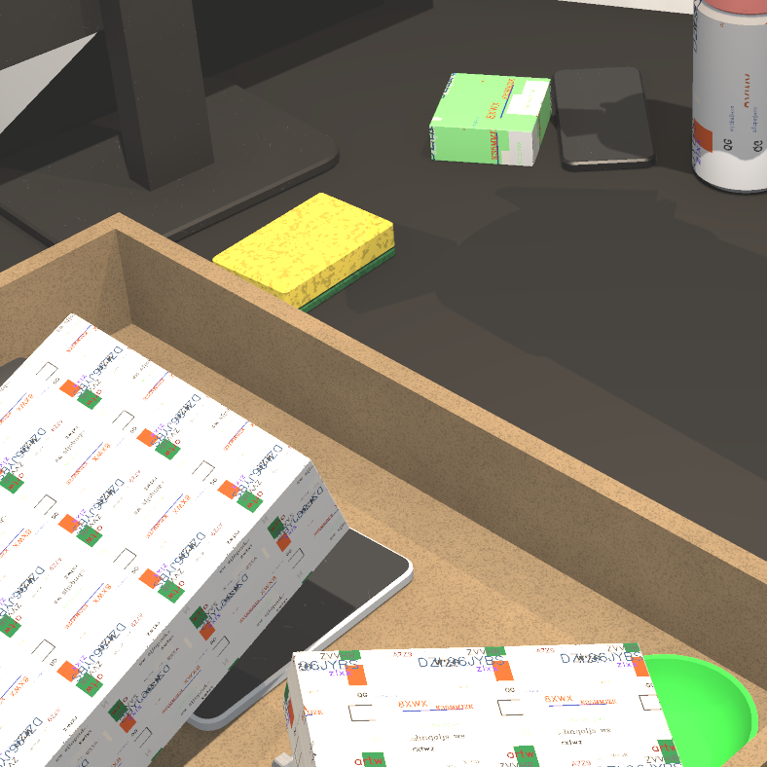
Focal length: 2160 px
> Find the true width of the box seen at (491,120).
roughly 0.3 ft
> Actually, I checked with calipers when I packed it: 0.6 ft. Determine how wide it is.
0.6 ft
